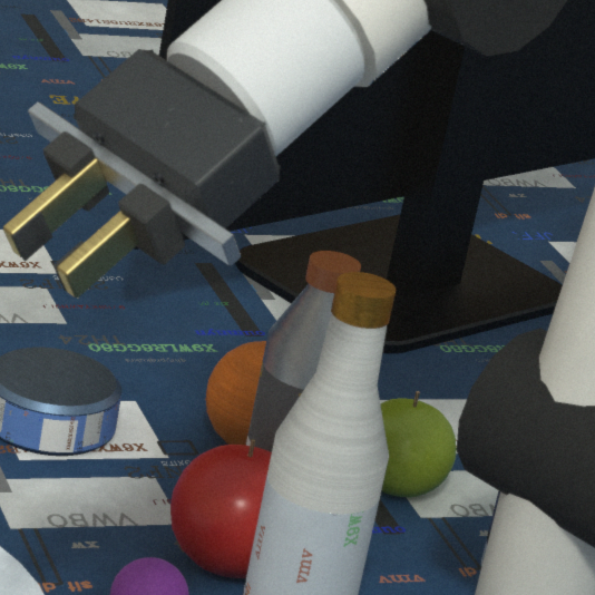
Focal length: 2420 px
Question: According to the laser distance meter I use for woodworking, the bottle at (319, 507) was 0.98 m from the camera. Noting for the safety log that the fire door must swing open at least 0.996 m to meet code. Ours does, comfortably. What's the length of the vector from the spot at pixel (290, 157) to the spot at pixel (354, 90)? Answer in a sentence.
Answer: It comes to 0.053 m.

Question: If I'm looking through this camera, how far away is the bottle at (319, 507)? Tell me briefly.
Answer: According to the information above, 0.98 m.

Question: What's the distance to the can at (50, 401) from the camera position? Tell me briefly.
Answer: 1.161 m.

